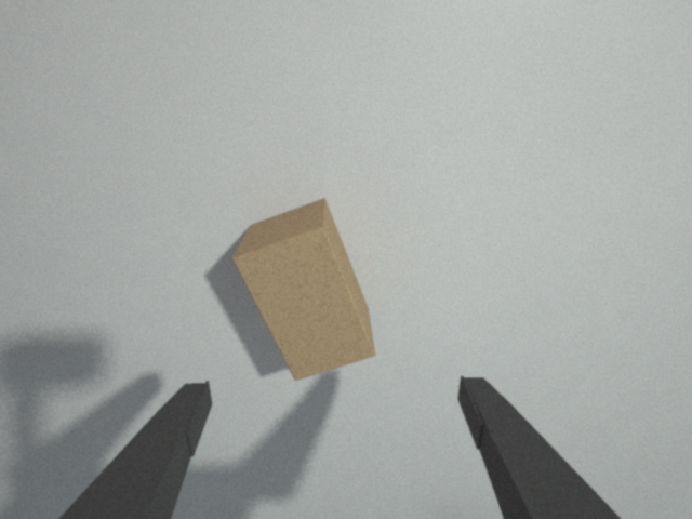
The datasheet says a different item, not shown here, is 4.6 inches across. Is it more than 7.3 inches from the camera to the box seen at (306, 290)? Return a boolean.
true
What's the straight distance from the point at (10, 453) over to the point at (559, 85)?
~18.5 inches
